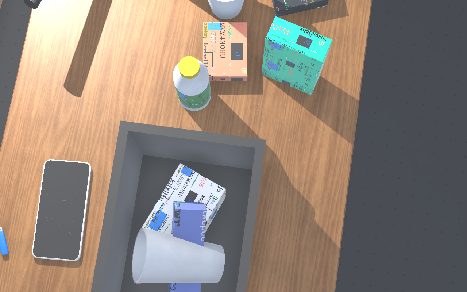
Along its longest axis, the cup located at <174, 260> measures 13 cm.
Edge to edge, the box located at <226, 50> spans 6.9 cm.
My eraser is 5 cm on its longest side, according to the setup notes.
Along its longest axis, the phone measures 15.3 cm.
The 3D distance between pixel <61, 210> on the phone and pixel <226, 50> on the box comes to 35.7 cm.
